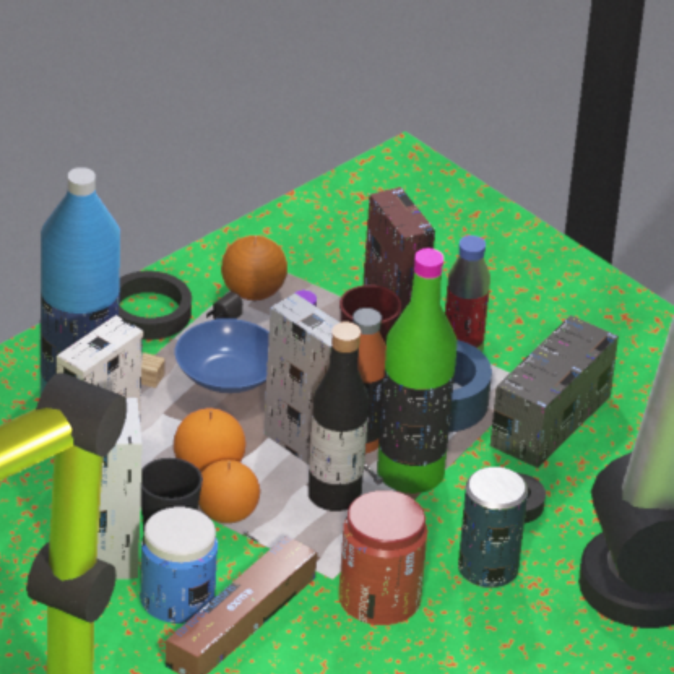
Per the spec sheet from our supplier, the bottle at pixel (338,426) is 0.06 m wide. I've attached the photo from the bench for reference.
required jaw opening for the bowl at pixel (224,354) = 0.11 m
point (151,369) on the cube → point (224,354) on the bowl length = 0.11 m
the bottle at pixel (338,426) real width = 0.06 m
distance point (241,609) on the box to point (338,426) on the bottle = 0.25 m
